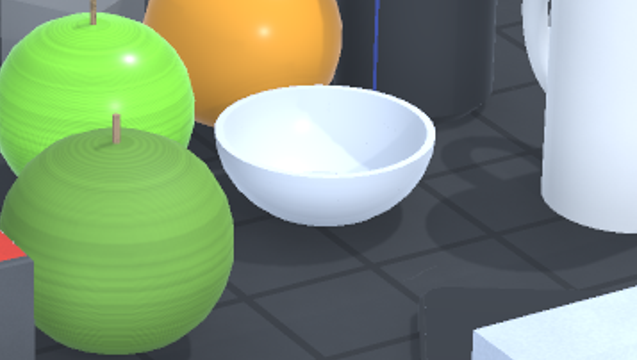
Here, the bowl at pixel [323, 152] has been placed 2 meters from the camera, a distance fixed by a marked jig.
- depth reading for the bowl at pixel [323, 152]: 2 meters
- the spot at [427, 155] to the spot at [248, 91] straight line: 0.1 meters
